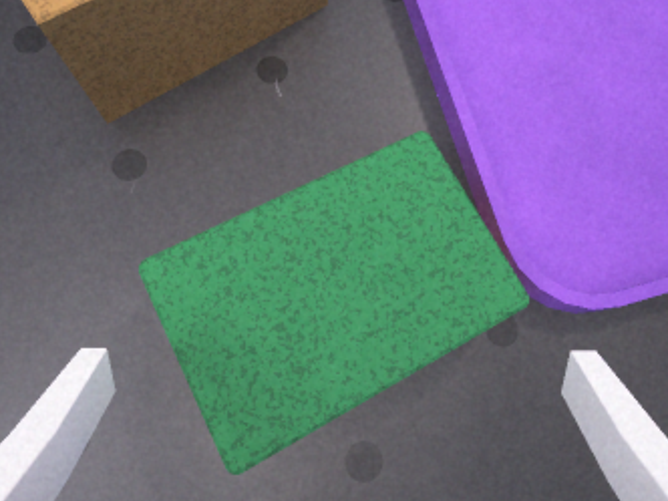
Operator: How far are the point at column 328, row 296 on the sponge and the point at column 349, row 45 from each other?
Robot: 3.9 inches
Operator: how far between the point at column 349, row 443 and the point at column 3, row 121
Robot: 5.7 inches
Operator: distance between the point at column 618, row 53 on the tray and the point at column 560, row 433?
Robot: 5.3 inches
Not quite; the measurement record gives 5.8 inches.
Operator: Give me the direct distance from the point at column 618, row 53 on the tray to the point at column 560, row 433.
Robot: 5.8 inches
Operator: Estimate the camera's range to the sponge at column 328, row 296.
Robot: 5.9 inches
